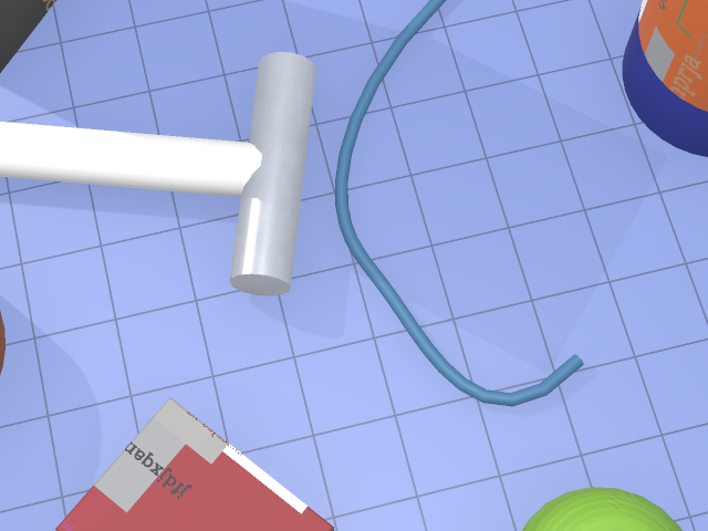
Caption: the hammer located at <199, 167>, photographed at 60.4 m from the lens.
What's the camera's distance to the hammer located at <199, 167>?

60.4 m can't be right. It looks like about 60.4 cm.

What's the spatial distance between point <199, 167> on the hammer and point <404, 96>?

That's roughly 10.8 cm.

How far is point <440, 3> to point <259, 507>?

roughly 26.4 cm

